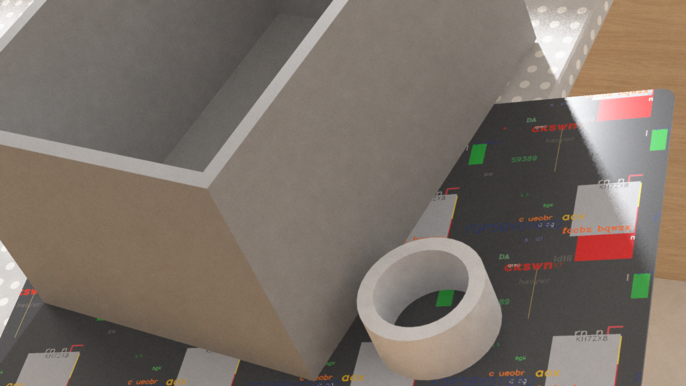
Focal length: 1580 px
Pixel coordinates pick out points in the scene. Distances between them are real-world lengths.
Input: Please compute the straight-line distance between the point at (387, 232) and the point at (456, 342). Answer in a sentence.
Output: The point at (387, 232) and the point at (456, 342) are 14.5 centimetres apart.
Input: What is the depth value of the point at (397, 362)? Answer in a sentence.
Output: The point at (397, 362) has a depth from the camera of 119.3 centimetres.
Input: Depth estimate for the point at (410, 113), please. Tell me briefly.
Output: The depth of the point at (410, 113) is 128.1 centimetres.
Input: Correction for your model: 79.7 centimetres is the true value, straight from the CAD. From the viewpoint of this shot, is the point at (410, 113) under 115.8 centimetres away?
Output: yes
